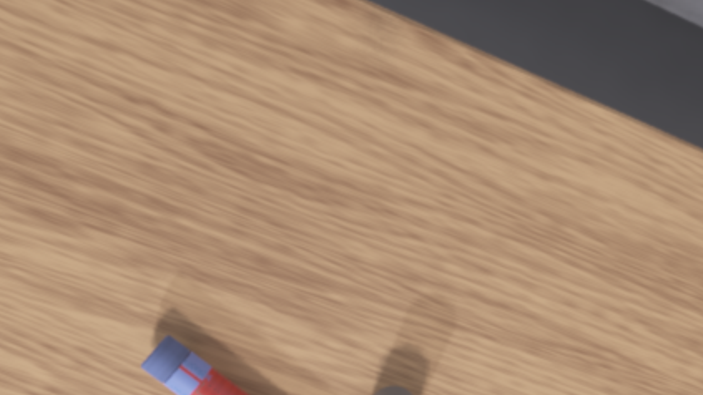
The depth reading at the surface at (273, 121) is 275 millimetres.
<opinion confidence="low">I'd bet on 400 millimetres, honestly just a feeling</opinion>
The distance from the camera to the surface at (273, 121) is 275 millimetres.
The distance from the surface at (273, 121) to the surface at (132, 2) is 74 millimetres.
